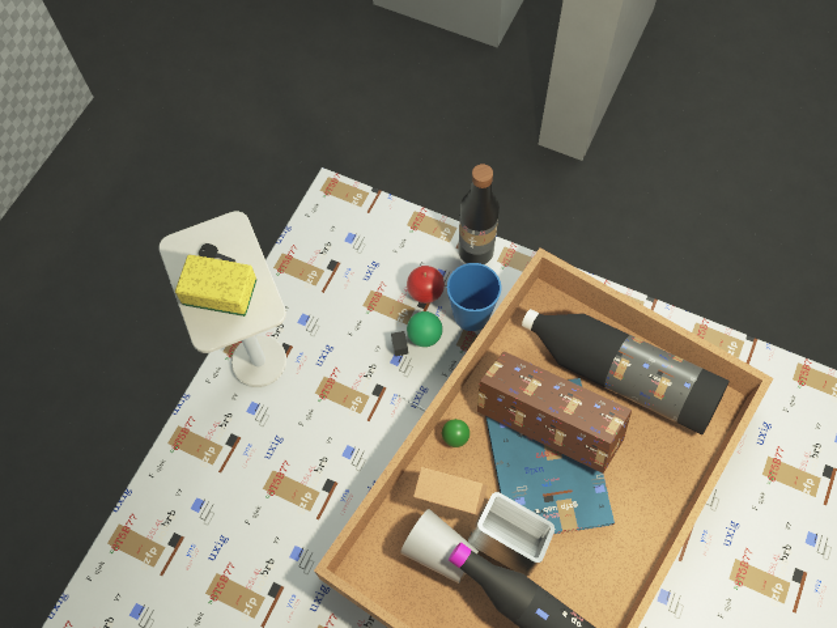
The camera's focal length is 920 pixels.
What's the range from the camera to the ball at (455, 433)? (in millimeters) 1355
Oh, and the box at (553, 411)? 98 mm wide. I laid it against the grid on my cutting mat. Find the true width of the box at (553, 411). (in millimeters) 98
